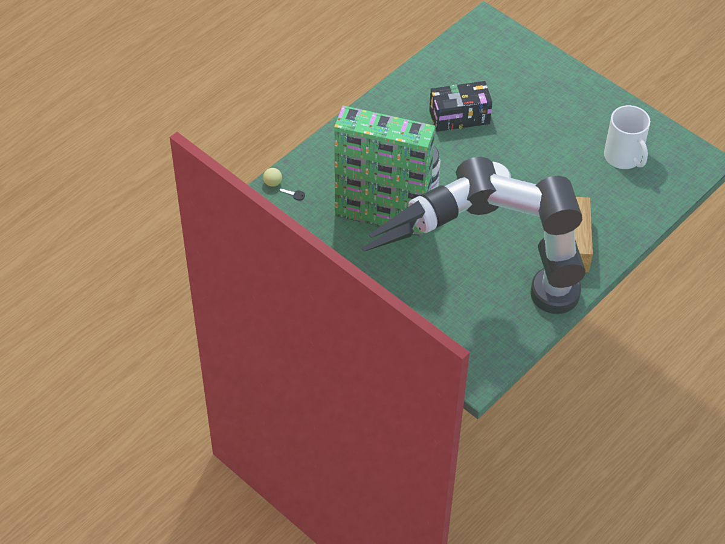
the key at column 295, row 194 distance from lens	3.27m.
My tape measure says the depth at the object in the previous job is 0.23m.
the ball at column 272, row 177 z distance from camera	3.26m.
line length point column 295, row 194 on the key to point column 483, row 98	0.47m.
